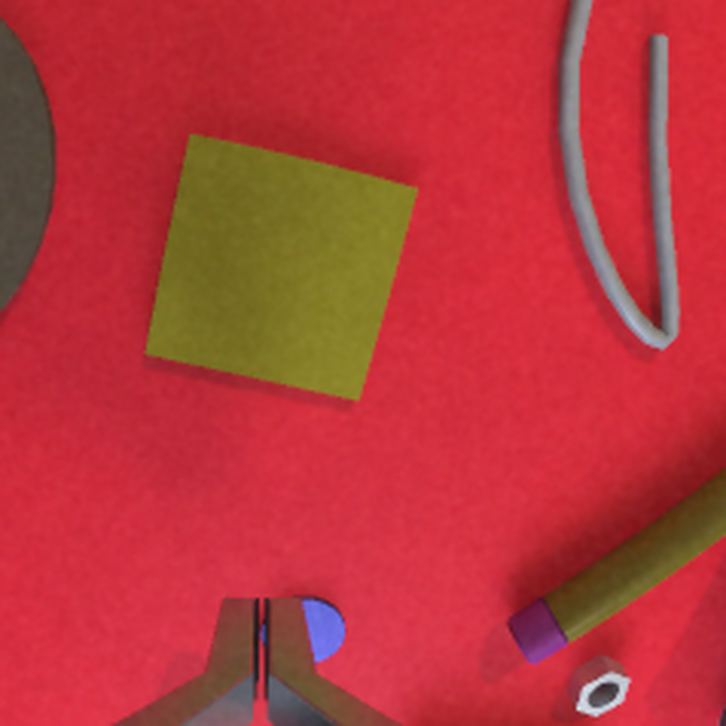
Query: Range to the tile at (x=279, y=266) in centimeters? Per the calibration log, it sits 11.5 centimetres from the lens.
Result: 11.5
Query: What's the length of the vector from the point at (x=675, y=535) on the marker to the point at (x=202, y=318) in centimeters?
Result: 10.3
